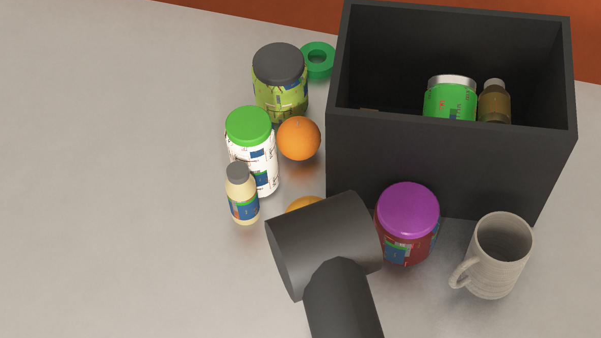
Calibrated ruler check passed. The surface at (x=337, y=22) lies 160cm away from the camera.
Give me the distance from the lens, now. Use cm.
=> 160
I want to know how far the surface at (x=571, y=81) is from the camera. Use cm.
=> 86.1
